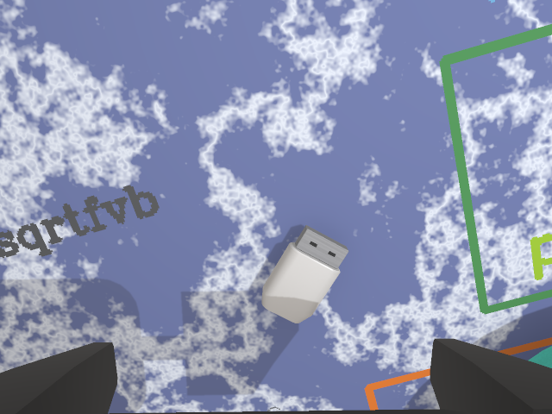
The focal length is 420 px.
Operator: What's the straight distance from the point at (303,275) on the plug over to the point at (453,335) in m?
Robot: 0.079m
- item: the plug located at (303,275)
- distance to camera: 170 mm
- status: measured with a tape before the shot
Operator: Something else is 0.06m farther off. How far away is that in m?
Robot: 0.23m
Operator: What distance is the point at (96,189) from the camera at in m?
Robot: 0.168m
